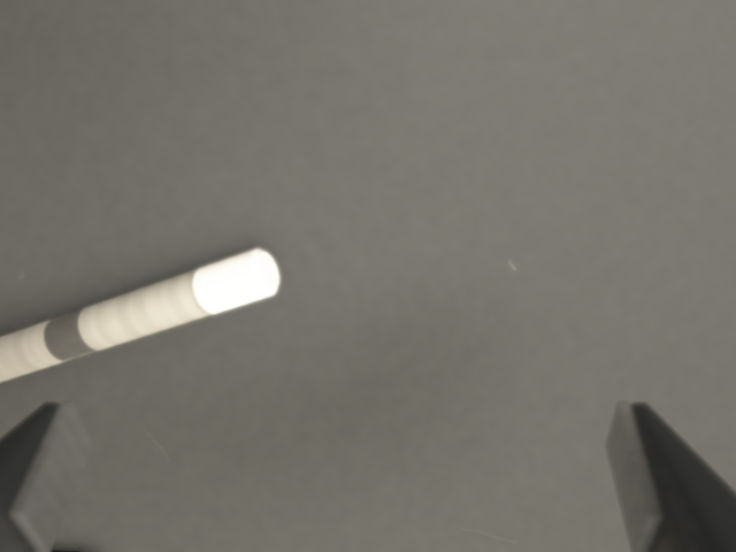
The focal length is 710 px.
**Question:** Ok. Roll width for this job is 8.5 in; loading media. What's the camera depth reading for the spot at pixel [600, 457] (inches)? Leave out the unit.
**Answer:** 7.2

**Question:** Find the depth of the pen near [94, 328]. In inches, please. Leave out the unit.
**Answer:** 5.7

